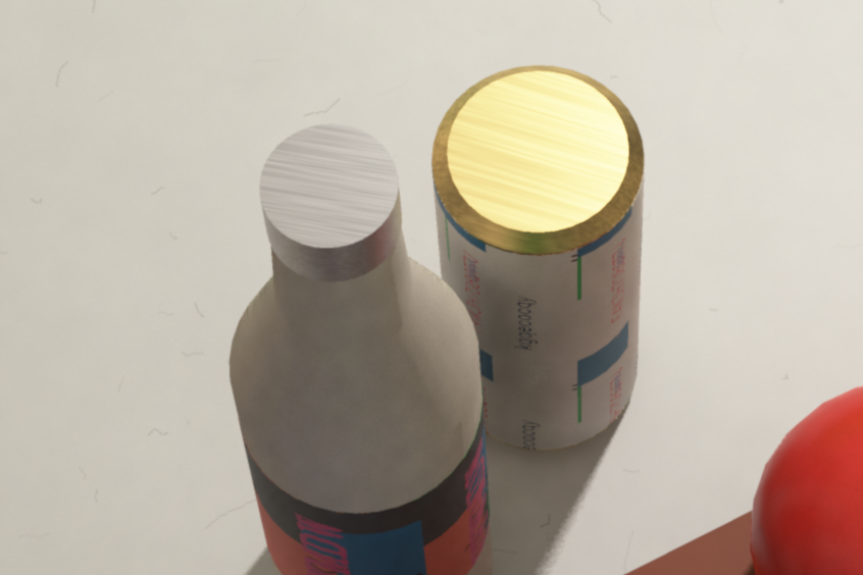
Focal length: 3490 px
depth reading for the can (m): 0.858
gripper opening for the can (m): 0.052
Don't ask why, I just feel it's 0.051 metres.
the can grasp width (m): 0.052
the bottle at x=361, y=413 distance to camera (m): 0.809
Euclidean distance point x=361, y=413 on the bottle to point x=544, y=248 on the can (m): 0.075
